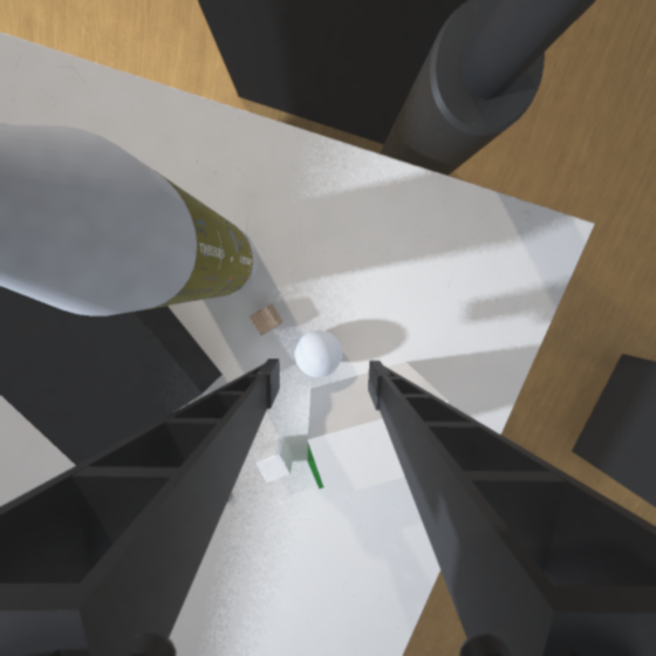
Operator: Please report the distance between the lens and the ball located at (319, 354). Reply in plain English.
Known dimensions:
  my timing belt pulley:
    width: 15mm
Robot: That's 190mm.
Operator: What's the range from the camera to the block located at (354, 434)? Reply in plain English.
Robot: Roughly 164mm.
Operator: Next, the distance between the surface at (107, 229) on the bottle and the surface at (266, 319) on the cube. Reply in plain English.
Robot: I get 136mm.
